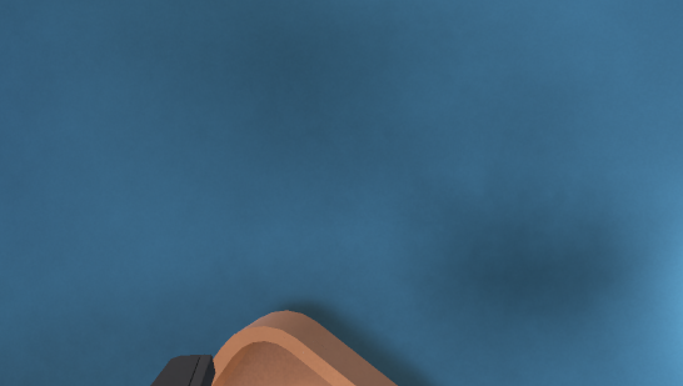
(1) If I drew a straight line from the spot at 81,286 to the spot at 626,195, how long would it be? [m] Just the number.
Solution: 0.2
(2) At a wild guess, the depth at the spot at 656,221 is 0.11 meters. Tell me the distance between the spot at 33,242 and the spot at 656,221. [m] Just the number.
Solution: 0.22
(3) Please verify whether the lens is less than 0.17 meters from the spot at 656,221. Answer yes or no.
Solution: no
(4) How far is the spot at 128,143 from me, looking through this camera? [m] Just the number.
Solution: 0.27
